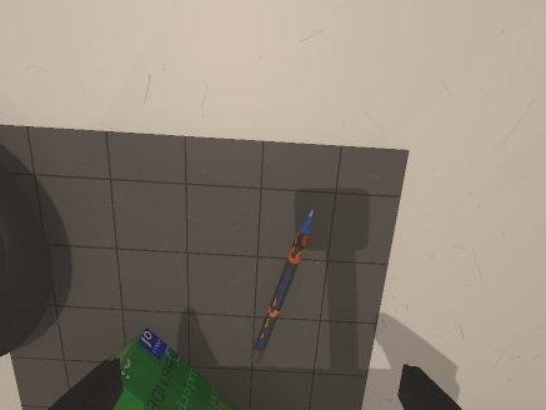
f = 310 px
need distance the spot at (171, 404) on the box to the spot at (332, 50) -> roughly 214mm
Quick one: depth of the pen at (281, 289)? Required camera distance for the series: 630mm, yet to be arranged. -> roughly 184mm
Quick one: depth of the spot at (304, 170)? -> roughly 172mm
